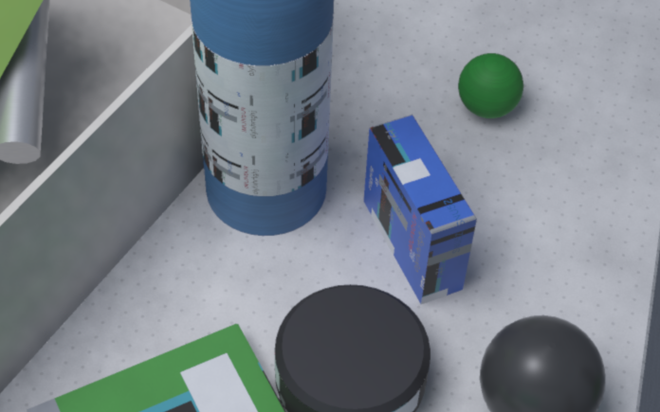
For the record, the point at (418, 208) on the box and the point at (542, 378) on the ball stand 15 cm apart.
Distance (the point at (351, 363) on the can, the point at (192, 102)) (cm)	23.9
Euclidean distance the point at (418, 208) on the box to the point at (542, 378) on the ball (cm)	15
